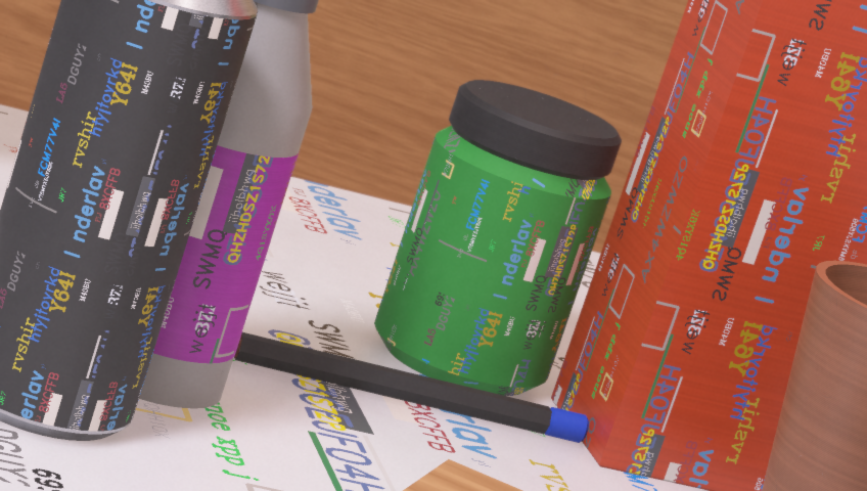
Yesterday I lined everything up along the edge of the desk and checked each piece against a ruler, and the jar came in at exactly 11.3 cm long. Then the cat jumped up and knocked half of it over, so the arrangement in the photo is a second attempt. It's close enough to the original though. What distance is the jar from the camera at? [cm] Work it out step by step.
Physical span: about 11.3 cm (your figure)
Endpoints: (452, 382), (546, 94)
Span in the image = sqrt((546 - 452)^2 + (382 - 94)^2) = 303 px
Focal length: about 2990 px
Distance from the camera = focal length * physical span / span in the image = 2990 * 11.3 / 303 = 111.5 cm
